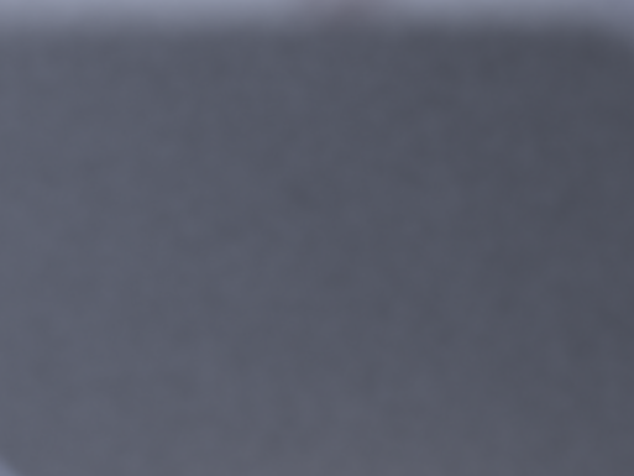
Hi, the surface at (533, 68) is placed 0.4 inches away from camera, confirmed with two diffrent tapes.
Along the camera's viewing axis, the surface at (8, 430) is 0.4 inches out.
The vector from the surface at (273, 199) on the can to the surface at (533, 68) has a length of 0.2 inches.
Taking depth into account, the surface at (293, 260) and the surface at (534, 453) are 0.2 inches apart.
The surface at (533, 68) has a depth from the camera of 0.4 inches.
